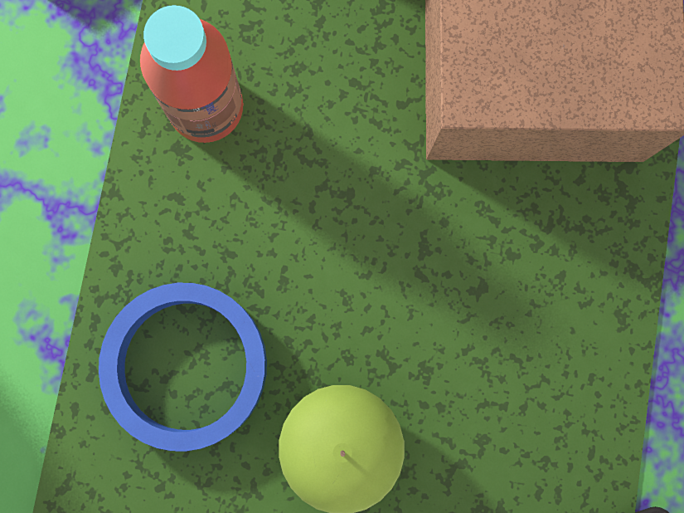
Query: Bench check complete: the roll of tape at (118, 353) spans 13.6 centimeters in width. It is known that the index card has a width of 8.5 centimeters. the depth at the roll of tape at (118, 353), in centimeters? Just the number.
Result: 84.4
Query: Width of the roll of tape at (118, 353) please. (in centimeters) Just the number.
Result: 13.6
